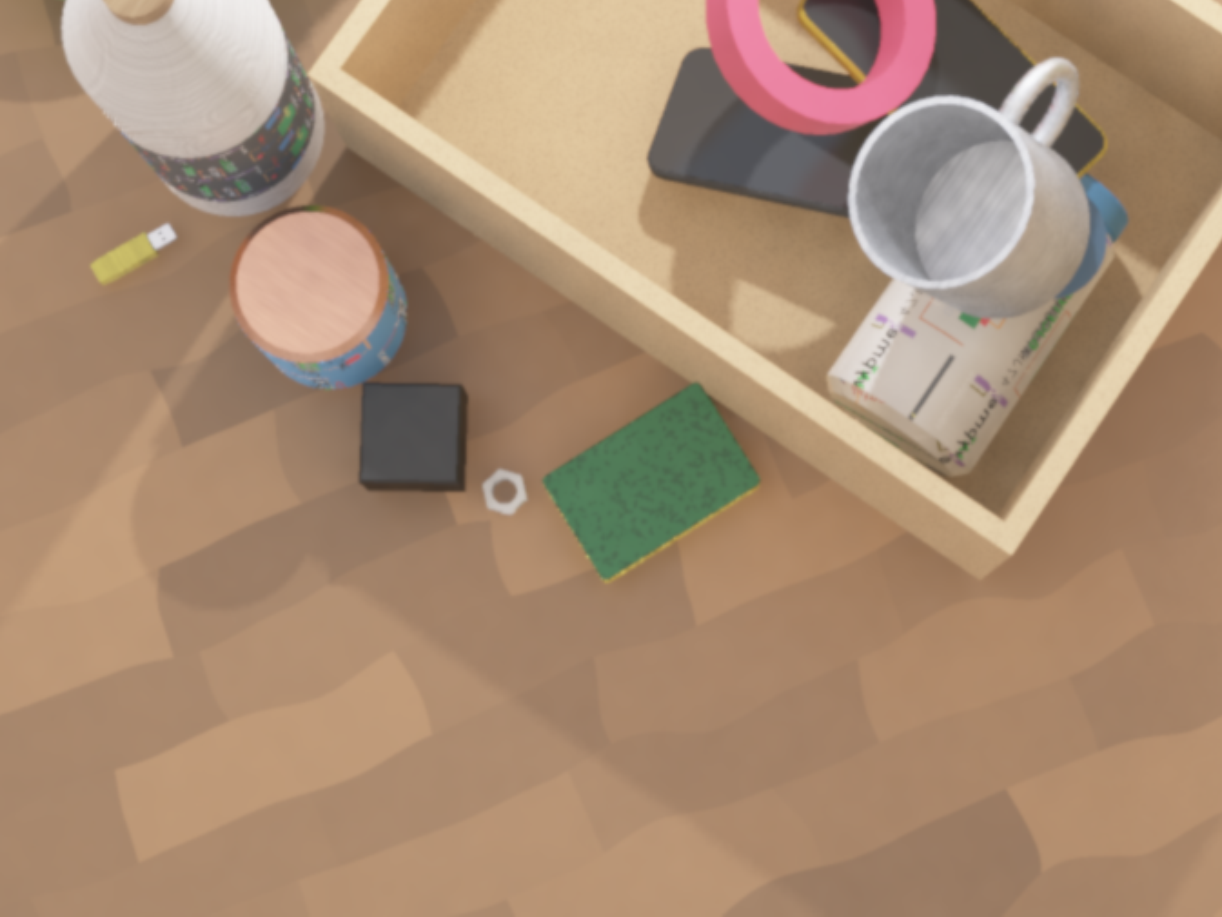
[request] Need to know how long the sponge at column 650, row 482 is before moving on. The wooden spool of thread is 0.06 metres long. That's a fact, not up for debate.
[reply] 0.09 metres
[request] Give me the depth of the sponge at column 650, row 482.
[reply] 1.62 metres
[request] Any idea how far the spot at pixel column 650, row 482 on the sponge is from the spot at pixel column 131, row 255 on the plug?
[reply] 0.28 metres
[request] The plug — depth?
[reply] 1.66 metres
